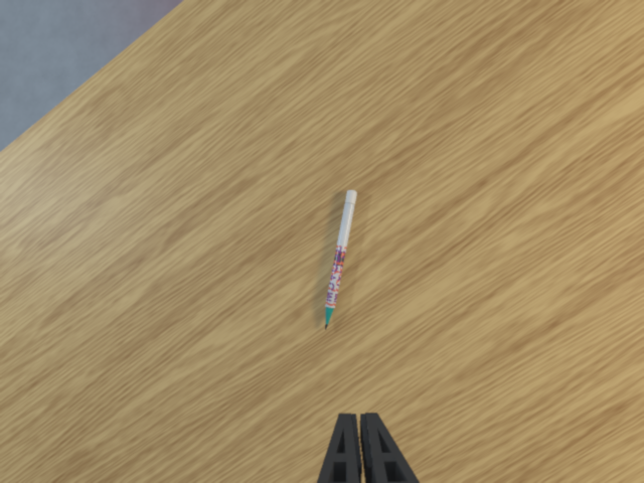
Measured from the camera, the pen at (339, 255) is 32.5 centimeters away.
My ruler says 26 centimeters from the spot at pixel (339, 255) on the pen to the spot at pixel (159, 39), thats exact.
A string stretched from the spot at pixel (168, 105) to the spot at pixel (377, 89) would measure 18.5 centimeters.
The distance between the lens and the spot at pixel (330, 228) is 33.7 centimeters.
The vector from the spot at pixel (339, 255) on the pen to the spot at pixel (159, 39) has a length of 26 centimeters.
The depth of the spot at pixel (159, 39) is 38.7 centimeters.
